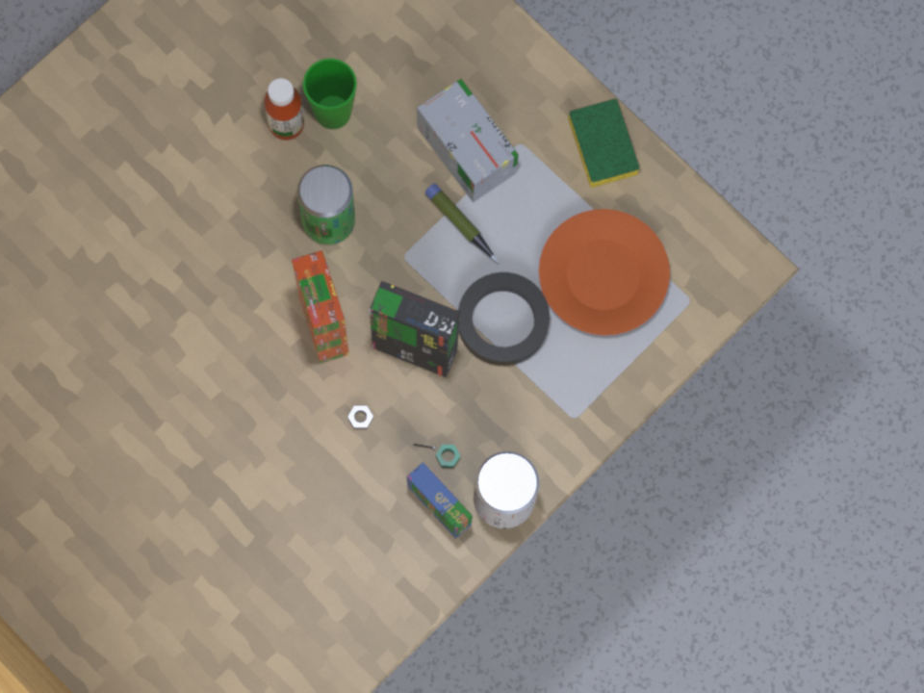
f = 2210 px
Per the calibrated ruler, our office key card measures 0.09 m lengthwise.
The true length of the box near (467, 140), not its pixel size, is 0.13 m.
